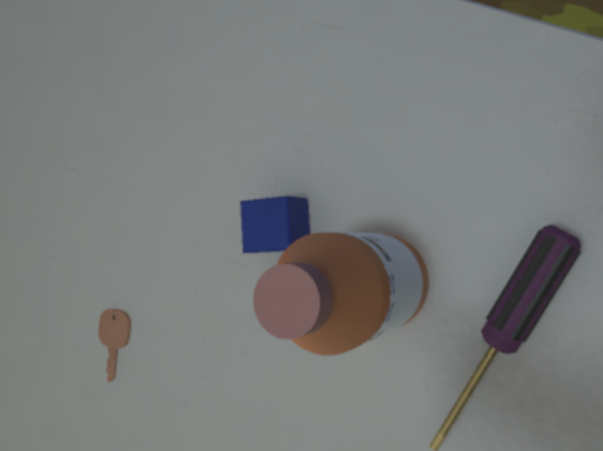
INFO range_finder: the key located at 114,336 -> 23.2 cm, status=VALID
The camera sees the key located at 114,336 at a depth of 23.2 cm.
